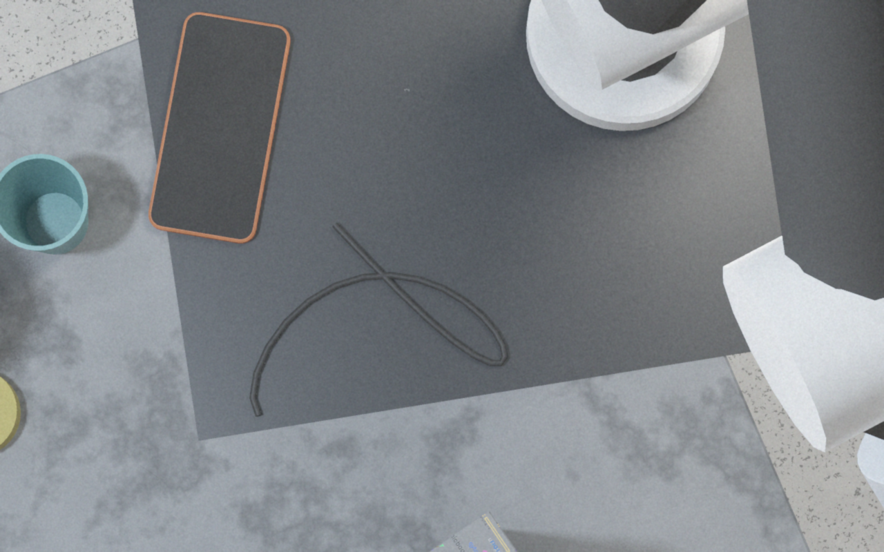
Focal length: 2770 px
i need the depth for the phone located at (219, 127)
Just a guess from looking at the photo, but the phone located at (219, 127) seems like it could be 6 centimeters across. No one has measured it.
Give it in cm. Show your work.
Actual size ≈ 7.6 cm
Edge pixels: (166, 118), (272, 137)
Size in the image = √((272 − 166)² + (137 − 118)²) = 108 px
Distance = focal length × actual size / size in the image = 2770 × 7.6 / 108 = 194.9 cm
